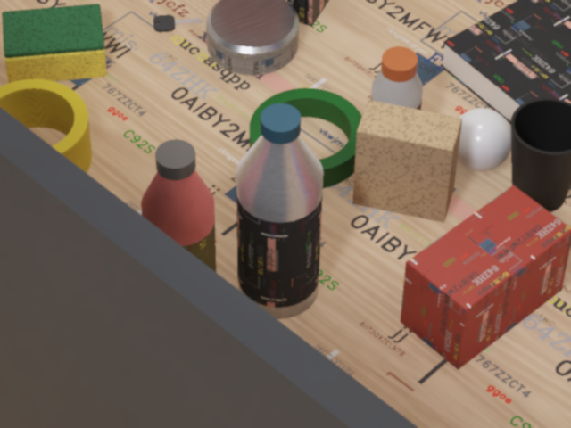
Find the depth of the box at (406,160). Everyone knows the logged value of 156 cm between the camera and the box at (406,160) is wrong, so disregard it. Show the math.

Physical span ≈ 8.4 cm
Edges: (356, 151), (455, 171)
Span in pixels = √((455 - 356)² + (171 - 151)²) = 101 px
Focal length ≈ 1830 px
Distance from the camera = focal length · physical span / span in pixels = 1830 · 8.4 / 101 = 152.2 cm
